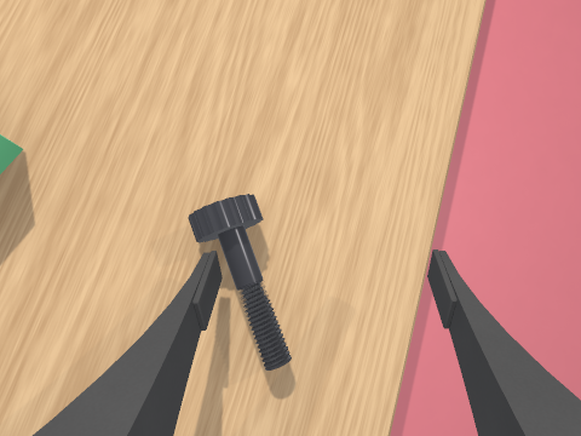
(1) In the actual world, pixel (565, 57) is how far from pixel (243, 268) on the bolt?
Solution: roughly 137.1 cm
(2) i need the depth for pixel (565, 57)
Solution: I'd estimate 109.6 cm.
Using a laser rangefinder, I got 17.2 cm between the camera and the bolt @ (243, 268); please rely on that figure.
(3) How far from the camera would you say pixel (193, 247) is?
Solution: 19.2 cm from the camera.
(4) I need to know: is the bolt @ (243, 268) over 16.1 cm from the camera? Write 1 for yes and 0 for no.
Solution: 1
